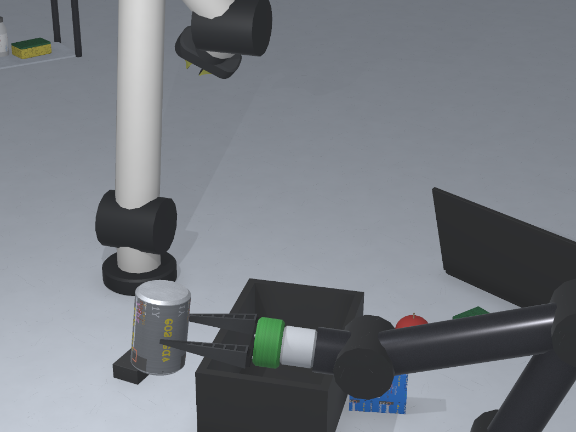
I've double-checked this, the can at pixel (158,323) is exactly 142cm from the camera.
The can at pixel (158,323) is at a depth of 142cm.
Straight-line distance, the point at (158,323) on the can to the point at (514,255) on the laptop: 79cm.
